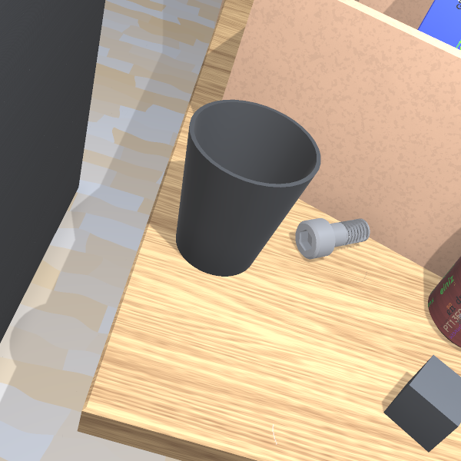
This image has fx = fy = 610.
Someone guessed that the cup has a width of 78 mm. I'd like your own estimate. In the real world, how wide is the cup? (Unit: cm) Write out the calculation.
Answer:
Depth ~ 40.4 cm
Edges: (186, 152), (282, 221)
Size in pixels = sqrt((282 - 186)**2 + (221 - 152)**2) = 118 px
True size = depth * size in pixels / focal length = 40.4 * 118 / 610 = 7.8 cm
